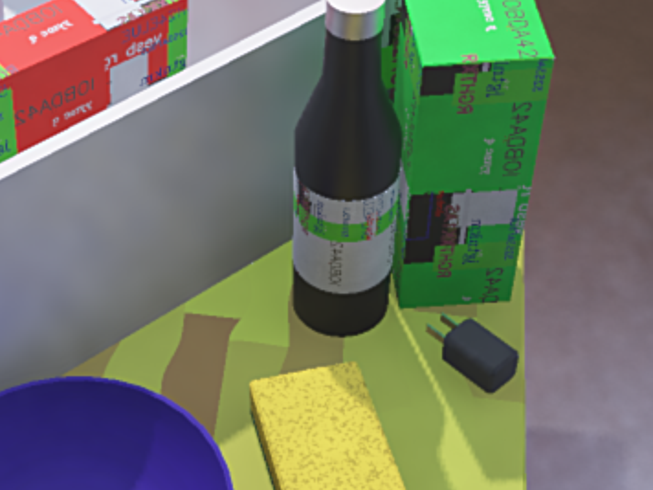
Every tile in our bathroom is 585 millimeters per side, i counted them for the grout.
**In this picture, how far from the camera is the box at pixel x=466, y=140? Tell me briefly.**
796 millimeters, roughly.

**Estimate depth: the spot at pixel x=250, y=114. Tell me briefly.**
It's 828 millimeters away.

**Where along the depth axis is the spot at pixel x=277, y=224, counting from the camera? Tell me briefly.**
It's 911 millimeters away.

